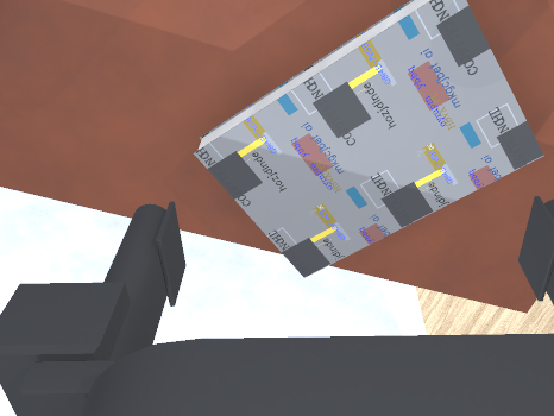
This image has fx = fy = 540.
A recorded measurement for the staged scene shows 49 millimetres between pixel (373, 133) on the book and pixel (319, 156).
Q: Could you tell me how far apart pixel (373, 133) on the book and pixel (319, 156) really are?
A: I get 49 millimetres.
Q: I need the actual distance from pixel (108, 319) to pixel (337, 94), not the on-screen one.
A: I get 354 millimetres.
